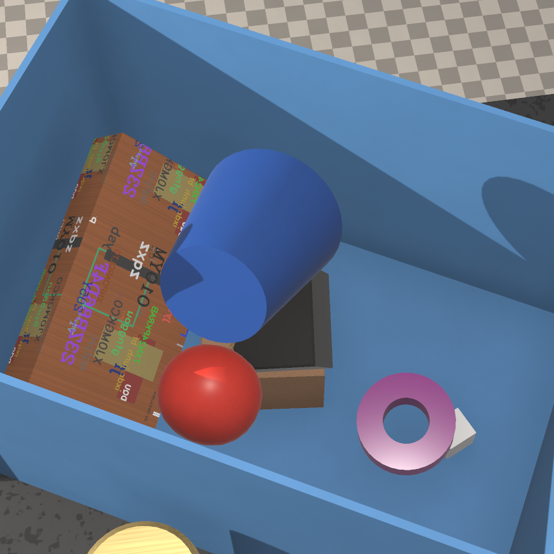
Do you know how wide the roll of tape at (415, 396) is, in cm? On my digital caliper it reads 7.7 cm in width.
7.7 cm

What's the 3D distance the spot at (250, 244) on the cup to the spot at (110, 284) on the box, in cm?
19.1 cm

